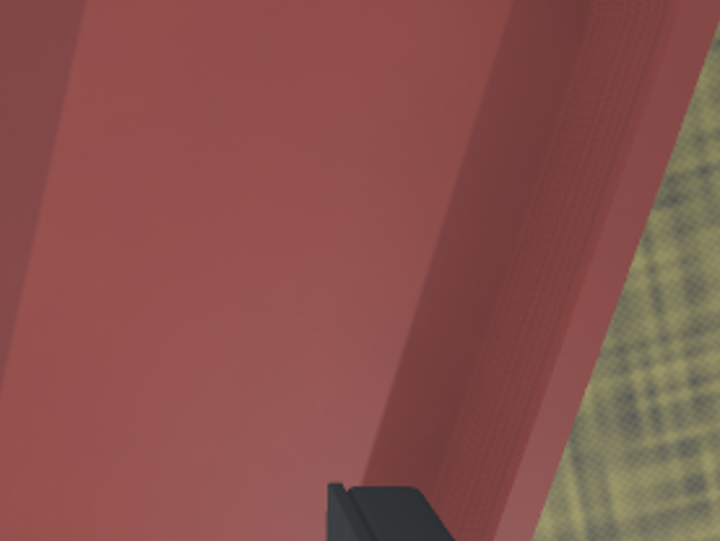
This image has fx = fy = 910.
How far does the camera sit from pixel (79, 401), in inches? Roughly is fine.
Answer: 9 inches
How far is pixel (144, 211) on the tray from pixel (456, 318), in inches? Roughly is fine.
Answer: 3 inches
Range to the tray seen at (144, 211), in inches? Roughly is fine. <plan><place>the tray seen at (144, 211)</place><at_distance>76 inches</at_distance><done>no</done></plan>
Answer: 9 inches
